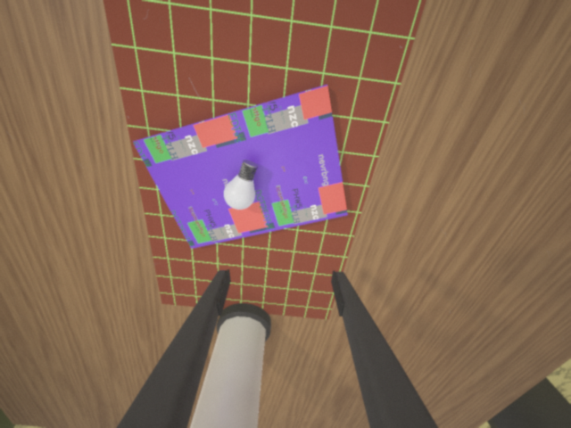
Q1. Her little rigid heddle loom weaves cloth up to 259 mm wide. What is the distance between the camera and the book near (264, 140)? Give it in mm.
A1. 237 mm

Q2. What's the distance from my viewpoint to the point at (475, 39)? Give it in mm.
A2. 206 mm

